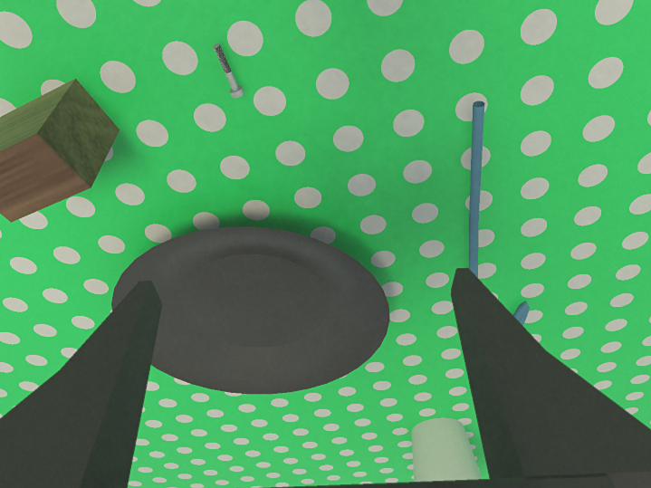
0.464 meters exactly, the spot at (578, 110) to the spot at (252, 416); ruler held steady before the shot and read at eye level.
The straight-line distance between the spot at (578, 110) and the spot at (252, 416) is 0.464 meters.
